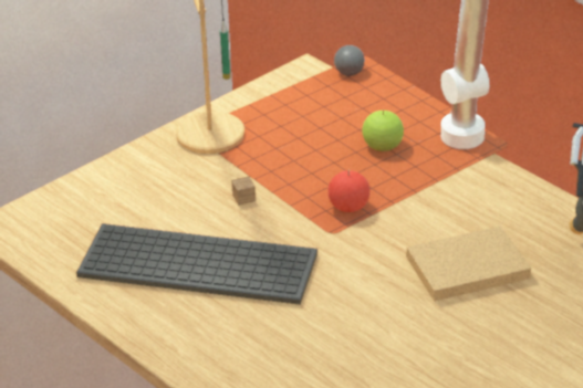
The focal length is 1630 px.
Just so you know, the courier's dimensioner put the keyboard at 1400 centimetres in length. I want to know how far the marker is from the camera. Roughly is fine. Looks like 258 centimetres.
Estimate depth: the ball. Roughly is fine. About 297 centimetres from the camera.
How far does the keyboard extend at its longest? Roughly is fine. That 1400 centimetres doesn't fit this picture. I'd estimate 36 centimetres.
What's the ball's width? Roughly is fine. The ball: about 5 centimetres.
